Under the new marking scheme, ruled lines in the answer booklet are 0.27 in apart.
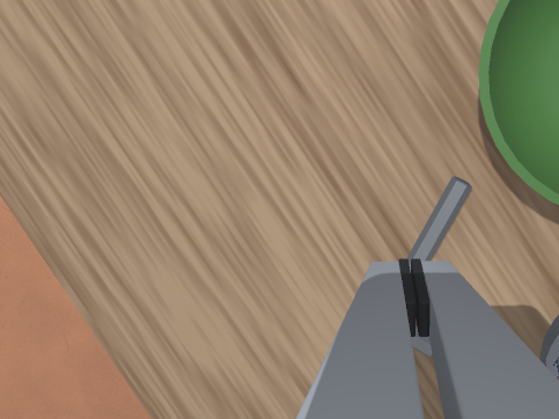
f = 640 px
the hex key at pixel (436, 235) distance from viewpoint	8.7 in.
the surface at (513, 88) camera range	7.8 in.
